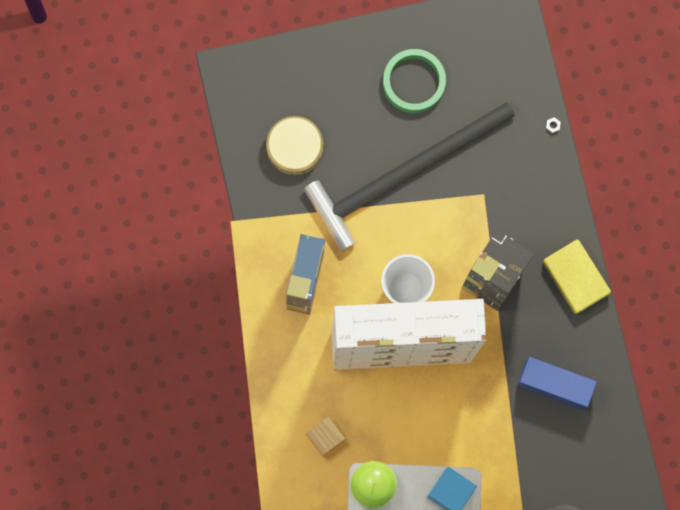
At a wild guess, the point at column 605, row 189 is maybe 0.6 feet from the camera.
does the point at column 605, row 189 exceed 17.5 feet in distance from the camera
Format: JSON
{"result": false}
